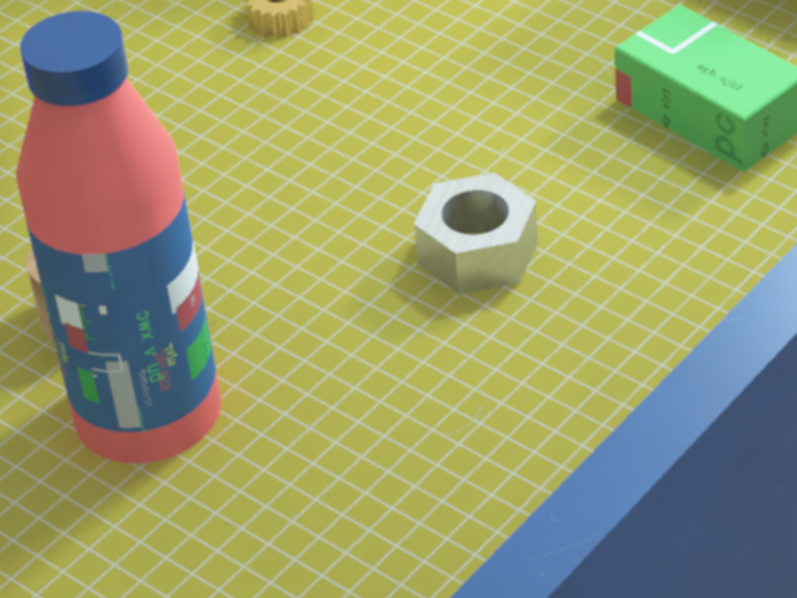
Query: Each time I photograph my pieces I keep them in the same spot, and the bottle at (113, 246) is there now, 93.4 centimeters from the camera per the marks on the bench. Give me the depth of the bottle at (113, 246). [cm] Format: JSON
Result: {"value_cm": 93.4}
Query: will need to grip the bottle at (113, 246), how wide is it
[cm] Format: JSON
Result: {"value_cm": 6}
